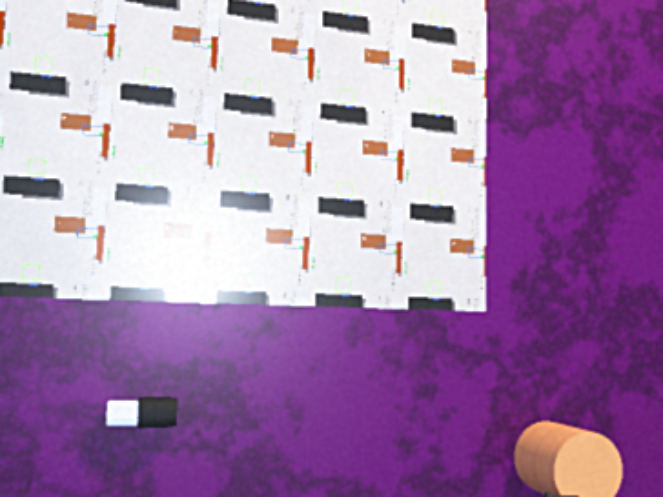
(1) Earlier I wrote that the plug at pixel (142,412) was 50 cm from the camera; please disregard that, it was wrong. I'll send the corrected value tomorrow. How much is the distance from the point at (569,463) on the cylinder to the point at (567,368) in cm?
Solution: About 7.1 cm.
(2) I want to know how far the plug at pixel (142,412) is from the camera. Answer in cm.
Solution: About 35.5 cm.
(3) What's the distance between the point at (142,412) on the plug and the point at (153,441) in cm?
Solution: About 2.2 cm.
